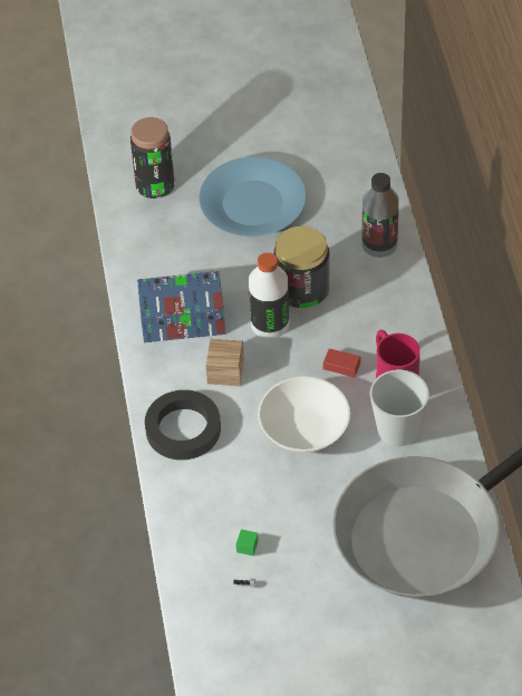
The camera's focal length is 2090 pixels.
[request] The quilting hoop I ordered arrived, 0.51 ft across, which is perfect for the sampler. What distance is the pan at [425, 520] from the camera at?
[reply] about 10.1 ft
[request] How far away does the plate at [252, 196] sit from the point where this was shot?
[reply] about 11.4 ft
